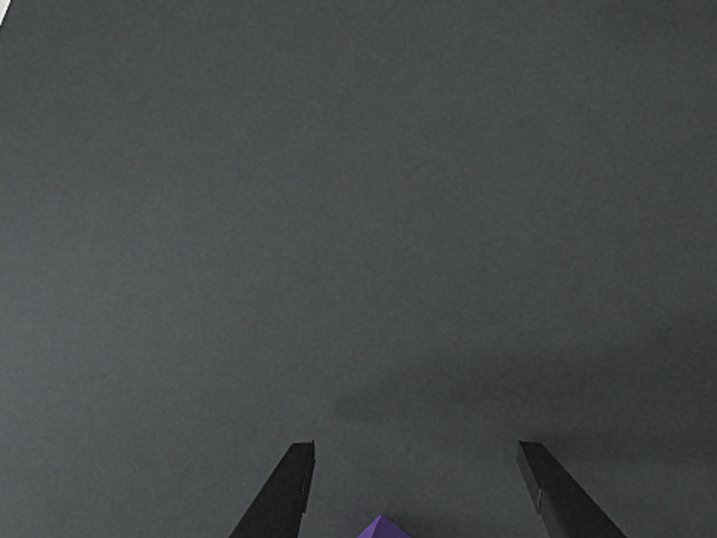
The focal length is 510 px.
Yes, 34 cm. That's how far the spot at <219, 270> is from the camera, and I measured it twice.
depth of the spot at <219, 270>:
34 cm
